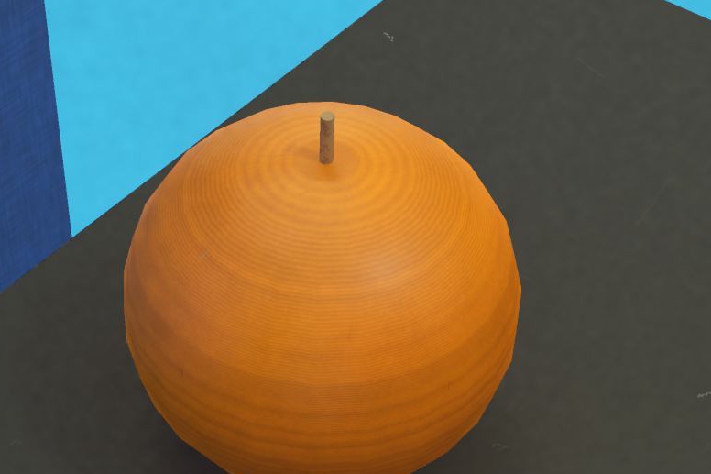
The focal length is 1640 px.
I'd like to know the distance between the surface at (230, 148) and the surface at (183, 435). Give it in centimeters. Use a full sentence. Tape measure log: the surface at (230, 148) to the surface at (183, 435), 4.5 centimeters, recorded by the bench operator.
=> Between the surface at (230, 148) and the surface at (183, 435), the distance is 4.5 centimeters.
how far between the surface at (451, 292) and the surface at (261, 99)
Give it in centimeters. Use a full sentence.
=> The straight-line distance between the surface at (451, 292) and the surface at (261, 99) is 11.7 centimeters.
